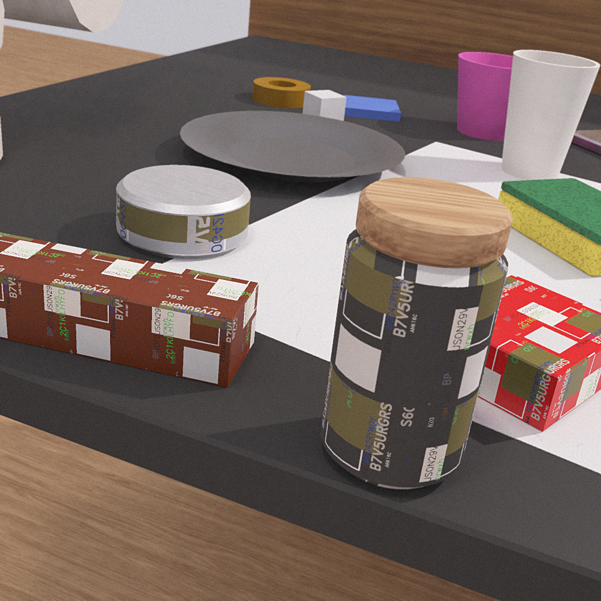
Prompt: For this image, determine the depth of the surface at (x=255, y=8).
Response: I'd estimate 1264 millimeters.

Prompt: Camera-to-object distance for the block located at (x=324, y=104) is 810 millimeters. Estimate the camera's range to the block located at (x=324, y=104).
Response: From what you told me, 810 millimeters.

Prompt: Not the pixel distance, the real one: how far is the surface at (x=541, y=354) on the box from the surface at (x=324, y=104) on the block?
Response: I get 497 millimeters.

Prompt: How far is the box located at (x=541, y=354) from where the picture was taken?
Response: The depth is 375 millimeters.

